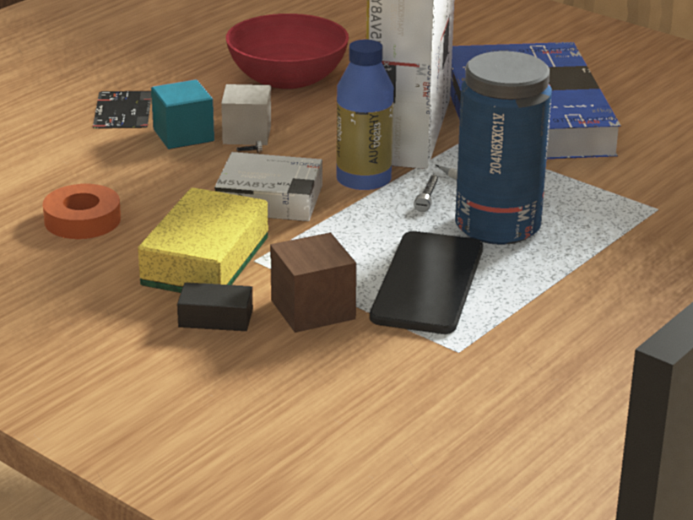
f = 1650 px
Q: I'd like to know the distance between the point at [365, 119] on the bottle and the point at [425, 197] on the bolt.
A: ~8.9 centimeters.
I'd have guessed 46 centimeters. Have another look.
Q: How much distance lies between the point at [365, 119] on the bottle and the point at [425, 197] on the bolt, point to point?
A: ~8.9 centimeters.
